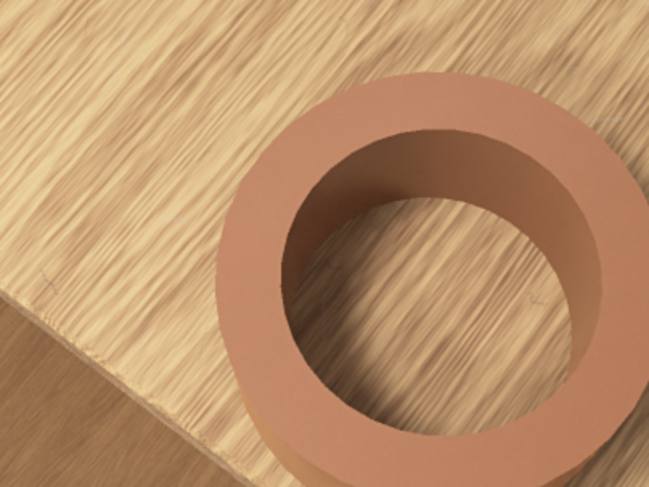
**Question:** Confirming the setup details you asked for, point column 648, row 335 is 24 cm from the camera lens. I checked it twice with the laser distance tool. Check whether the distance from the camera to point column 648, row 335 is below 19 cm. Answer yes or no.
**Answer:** no

